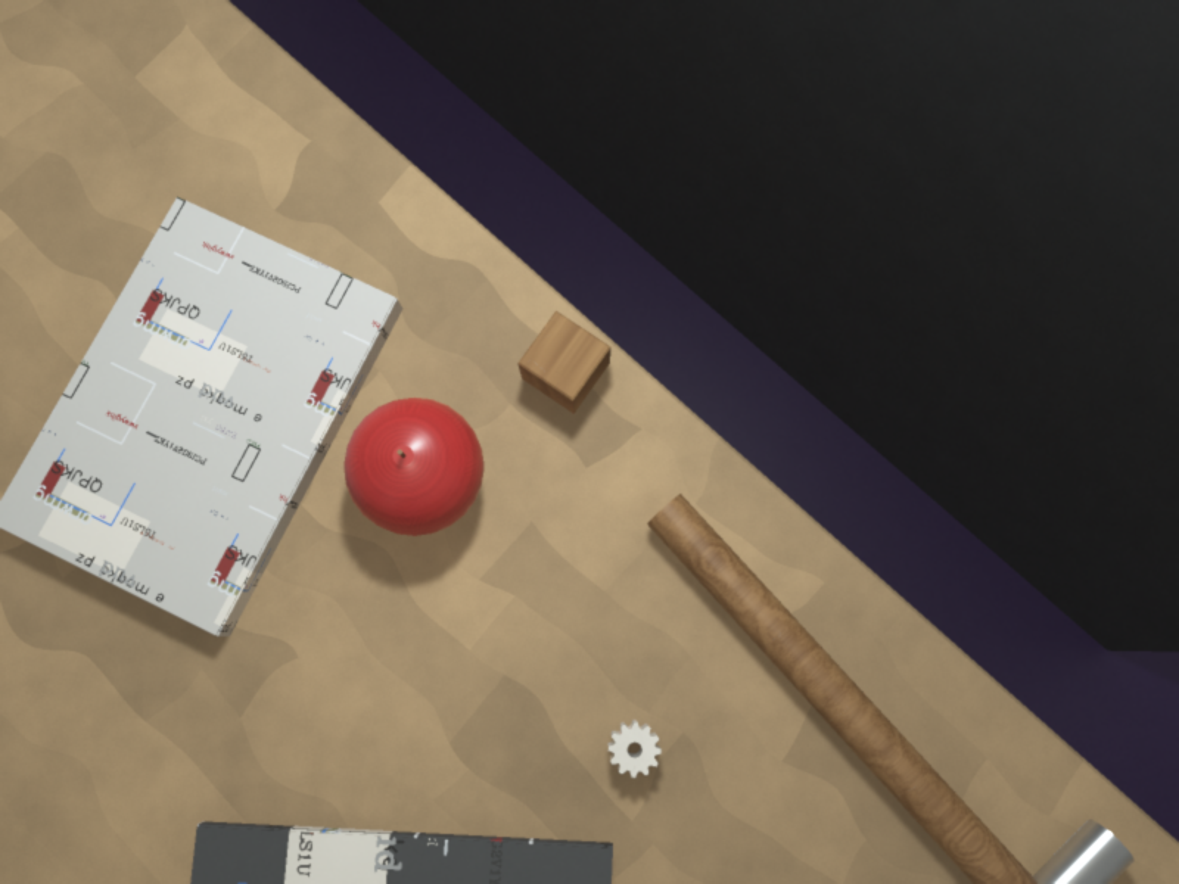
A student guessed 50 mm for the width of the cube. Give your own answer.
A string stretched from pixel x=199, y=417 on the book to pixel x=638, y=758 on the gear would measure 298 mm.
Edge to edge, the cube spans 39 mm.
